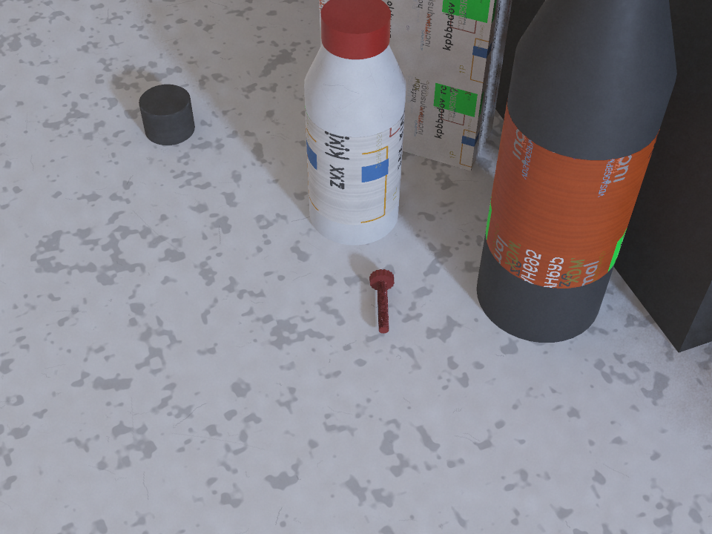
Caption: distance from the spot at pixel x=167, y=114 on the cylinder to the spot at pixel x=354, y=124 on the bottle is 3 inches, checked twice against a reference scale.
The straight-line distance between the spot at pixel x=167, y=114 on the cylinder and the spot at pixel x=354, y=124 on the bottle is 3 inches.
